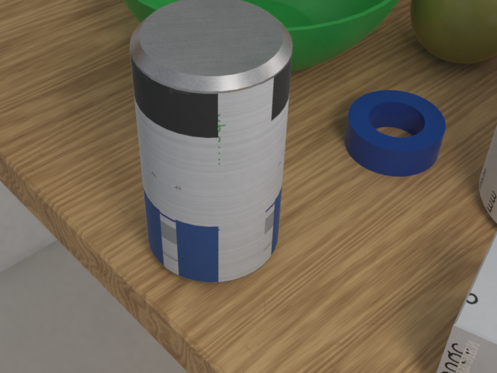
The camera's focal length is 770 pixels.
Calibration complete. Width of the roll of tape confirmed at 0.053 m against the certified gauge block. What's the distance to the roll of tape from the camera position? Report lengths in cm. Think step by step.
True size = 5.3 cm (from the question)
Edges: (346, 126), (441, 140)
Size in pixels = √((441 − 346)² + (140 − 126)²) = 96 px
Depth = focal length × true size ÷ size in pixels = 770 × 5.3 ÷ 96 = 42.5 cm
